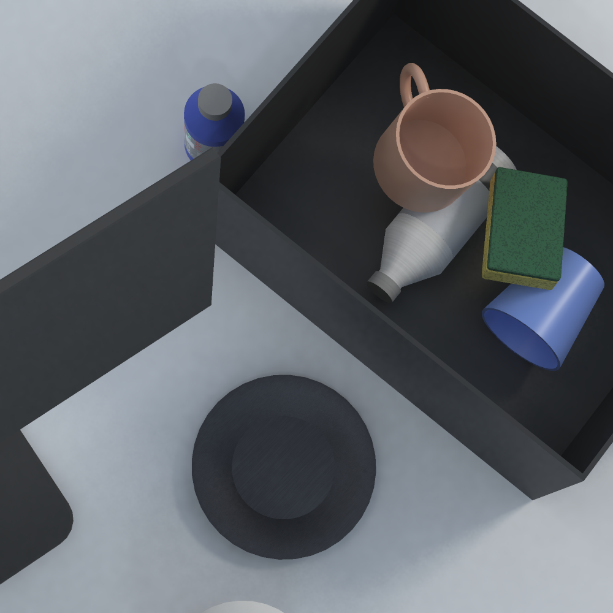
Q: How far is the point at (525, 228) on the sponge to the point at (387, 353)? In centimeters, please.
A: 16.6 cm
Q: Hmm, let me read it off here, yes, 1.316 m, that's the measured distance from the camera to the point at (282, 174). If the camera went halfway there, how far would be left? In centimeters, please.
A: 65.8 cm
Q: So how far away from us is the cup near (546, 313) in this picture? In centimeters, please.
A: 121.8 cm
